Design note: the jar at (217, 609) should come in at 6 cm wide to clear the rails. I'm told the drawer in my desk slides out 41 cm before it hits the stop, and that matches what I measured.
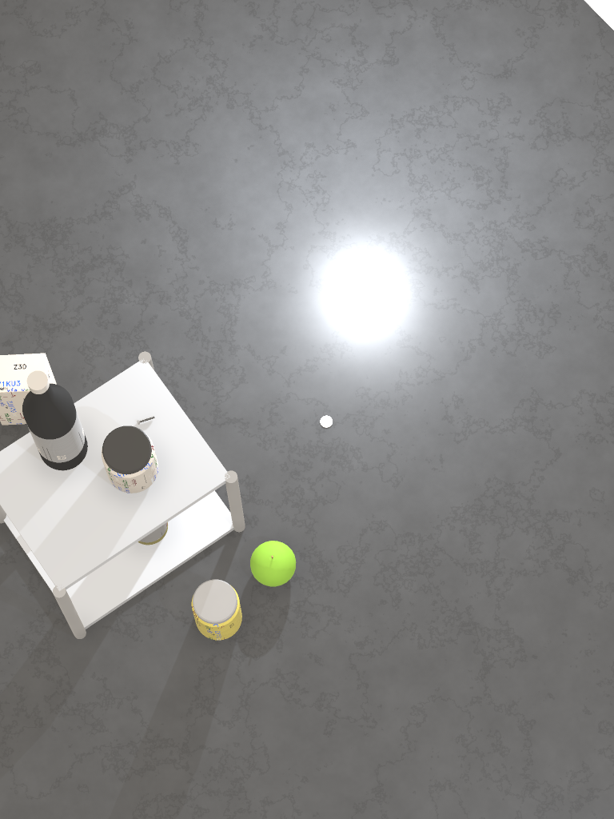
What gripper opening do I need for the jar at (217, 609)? Approx. 7 cm
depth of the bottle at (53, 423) Approx. 313 cm
